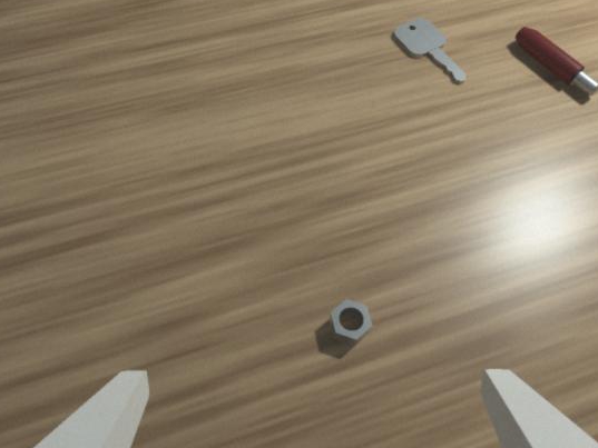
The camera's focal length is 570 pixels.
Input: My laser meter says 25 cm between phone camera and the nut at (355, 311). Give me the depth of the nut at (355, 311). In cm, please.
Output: 25 cm
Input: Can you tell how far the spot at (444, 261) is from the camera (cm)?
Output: 27 cm
